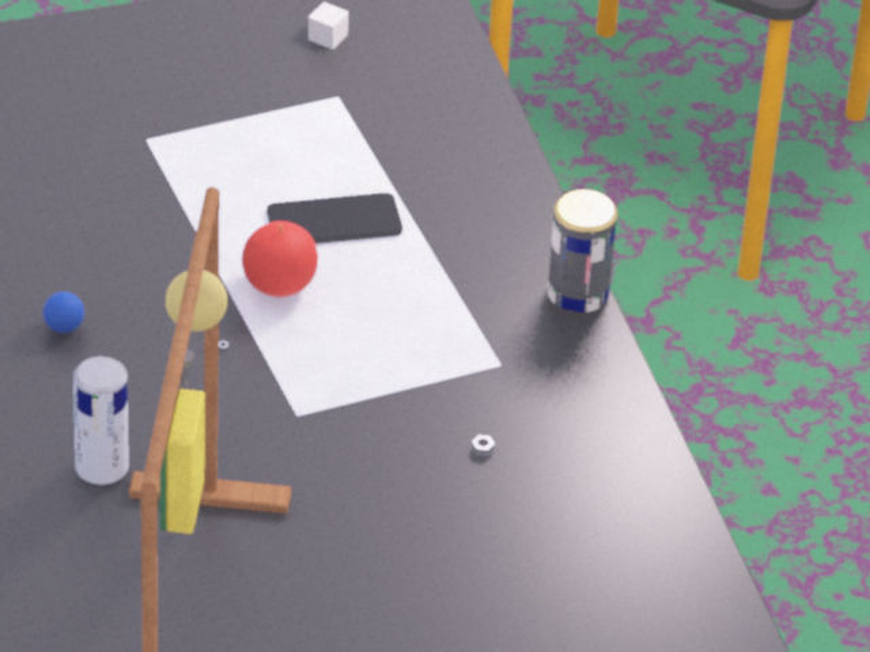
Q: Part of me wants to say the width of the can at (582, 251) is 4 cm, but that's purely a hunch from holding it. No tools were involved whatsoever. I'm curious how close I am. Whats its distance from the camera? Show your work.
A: Actual size ≈ 6.4 cm
Endpoints: (550, 249), (611, 254)
Size in pixels = sqrt((611 - 550)^2 + (254 - 249)^2) = 61 px
Focal length ≈ 3940 px
Distance from the camera = focal length * actual size / size in pixels = 3940 * 6.4 / 61 = 413.4 cm
